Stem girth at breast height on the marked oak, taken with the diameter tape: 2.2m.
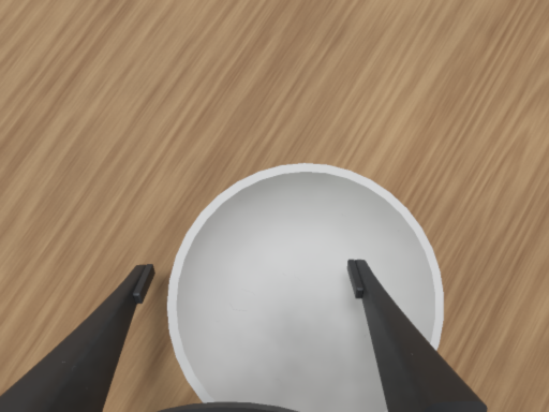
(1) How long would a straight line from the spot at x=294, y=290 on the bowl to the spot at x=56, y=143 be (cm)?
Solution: Close to 11.9 cm.
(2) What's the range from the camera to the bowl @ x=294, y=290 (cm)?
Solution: Approximately 14.8 cm.
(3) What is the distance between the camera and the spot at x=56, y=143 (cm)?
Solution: It's 15.1 cm away.
